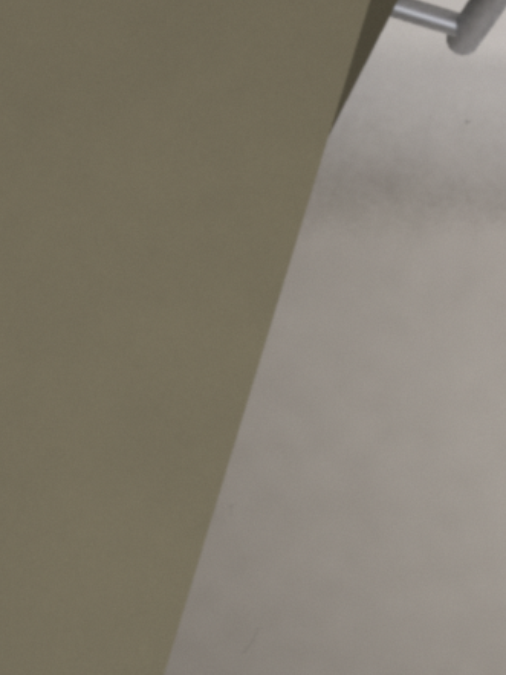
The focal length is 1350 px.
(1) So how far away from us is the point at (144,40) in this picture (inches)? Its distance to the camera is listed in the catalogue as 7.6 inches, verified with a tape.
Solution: 7.6 inches
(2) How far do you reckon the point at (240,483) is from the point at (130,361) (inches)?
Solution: 9.4 inches
